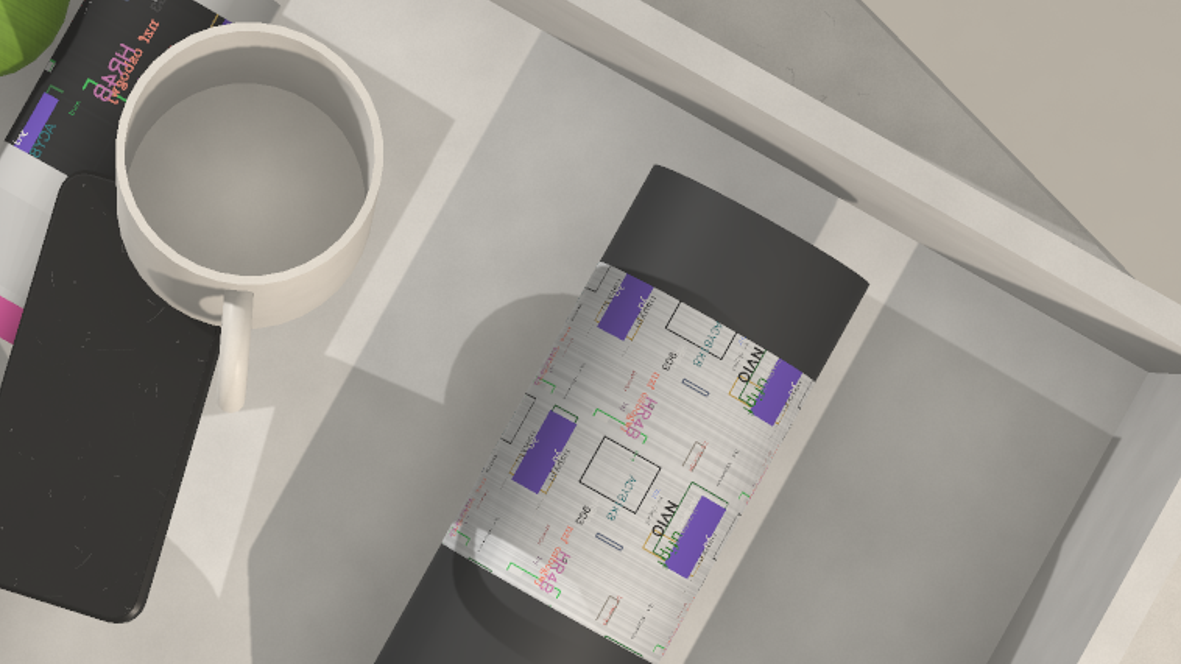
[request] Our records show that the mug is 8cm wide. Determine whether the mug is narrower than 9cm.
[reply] Yes.
